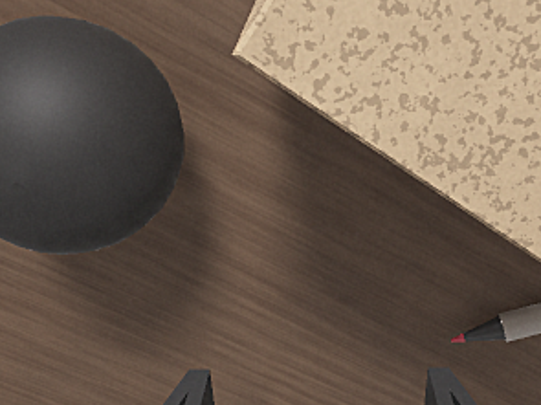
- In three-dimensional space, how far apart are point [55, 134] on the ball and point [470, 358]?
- Close to 15 centimetres.
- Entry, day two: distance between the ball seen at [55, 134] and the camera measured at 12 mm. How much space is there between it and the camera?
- That 12 mm doesn't fit this picture. I'd estimate 12 centimetres.
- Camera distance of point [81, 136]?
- Its depth is about 12 centimetres.
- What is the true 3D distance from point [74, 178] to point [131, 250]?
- Straight line: 7 centimetres.
